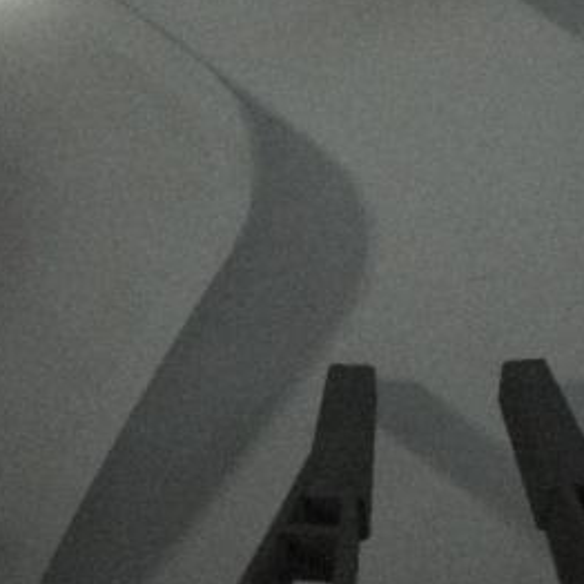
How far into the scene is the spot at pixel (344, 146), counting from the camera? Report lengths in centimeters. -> Roughly 10.4 centimeters.
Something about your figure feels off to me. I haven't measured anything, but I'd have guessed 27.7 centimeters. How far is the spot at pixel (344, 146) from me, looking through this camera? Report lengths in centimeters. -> Roughly 10.4 centimeters.
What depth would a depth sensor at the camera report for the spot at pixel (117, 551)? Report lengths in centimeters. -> Roughly 14 centimeters.
